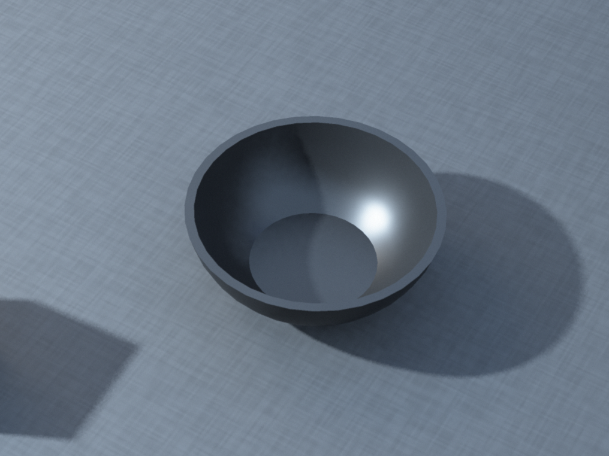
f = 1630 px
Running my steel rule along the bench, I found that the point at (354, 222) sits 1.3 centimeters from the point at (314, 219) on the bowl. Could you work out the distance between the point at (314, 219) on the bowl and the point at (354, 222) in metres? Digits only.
0.013

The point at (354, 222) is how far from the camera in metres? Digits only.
0.534

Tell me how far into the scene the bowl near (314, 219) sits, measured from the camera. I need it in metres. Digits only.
0.535

